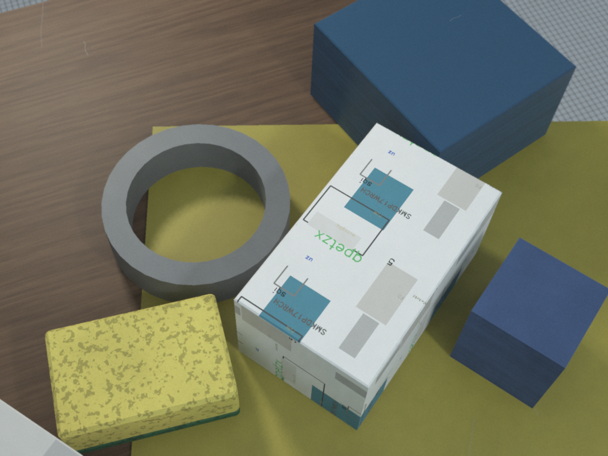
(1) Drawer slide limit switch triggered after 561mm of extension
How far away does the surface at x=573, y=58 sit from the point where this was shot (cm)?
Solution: Approx. 152 cm
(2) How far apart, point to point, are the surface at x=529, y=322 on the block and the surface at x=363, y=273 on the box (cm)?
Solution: Approx. 7.9 cm
